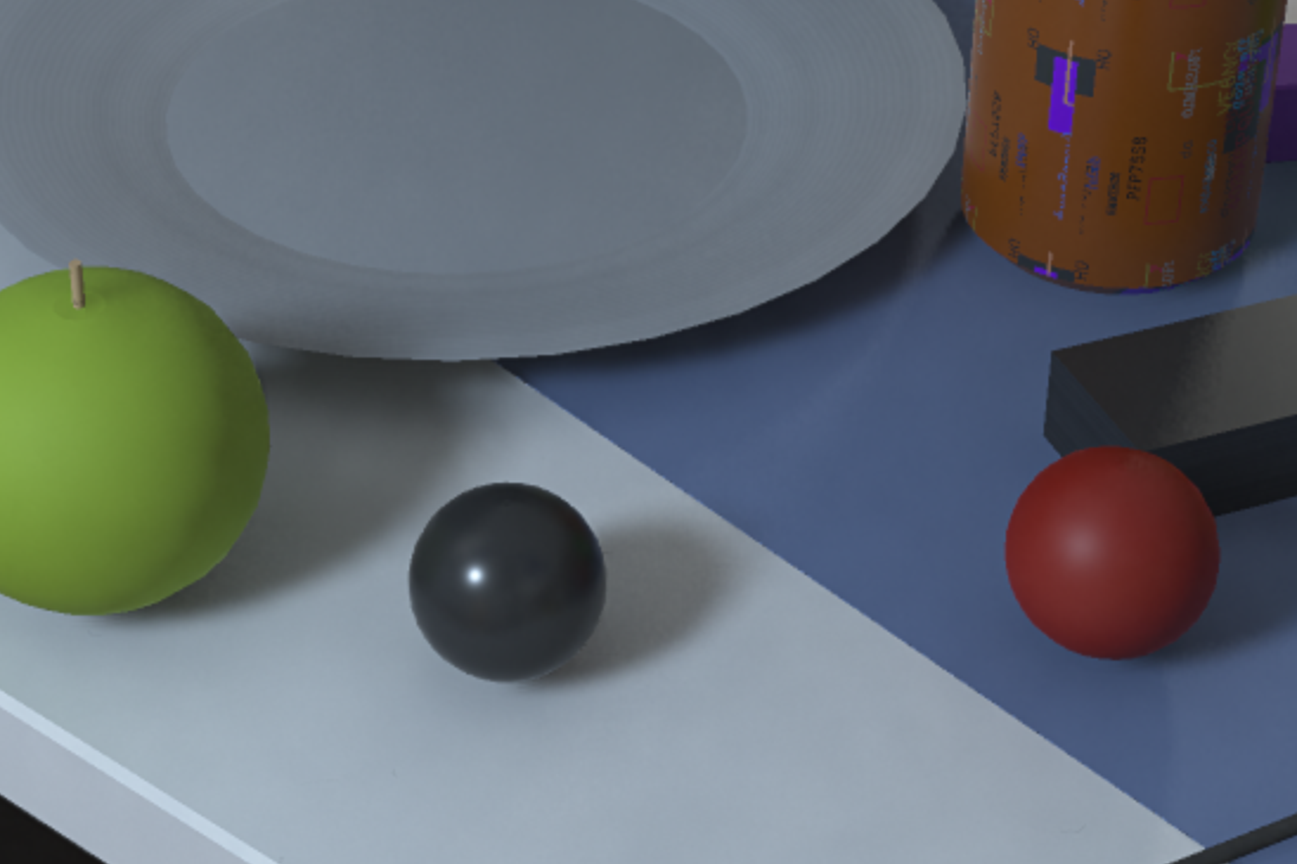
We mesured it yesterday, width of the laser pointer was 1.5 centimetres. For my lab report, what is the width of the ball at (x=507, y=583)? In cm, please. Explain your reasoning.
Distance: about 64.9 cm
Endpoints: (408, 583), (604, 583)
Size in pixels = 604 - 408 = 196 px
Focal length: about 3300 px
Physical size = distance * size in pixels / focal length = 64.9 * 196 / 3300 = 3.9 cm
